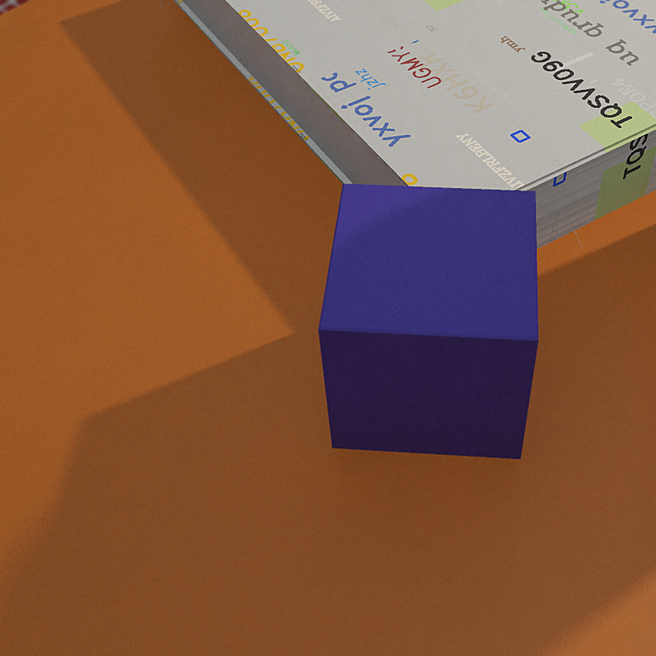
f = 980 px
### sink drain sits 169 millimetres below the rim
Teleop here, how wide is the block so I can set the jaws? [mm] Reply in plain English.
The block measures 44 millimetres across.

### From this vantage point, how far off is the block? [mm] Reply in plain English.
Along the camera's viewing axis, the block is 197 millimetres out.

